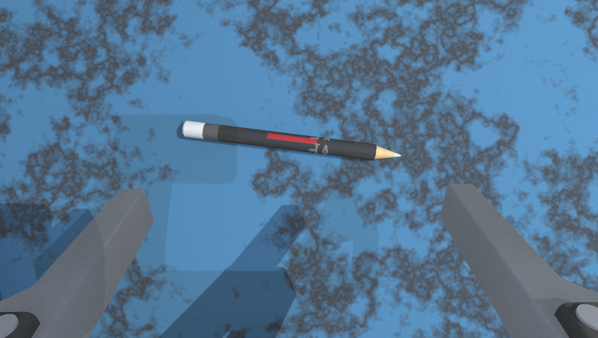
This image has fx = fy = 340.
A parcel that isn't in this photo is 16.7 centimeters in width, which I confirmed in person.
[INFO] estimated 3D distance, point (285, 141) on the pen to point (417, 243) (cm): 8
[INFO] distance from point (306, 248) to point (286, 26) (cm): 10.9
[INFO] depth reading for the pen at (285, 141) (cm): 15.9
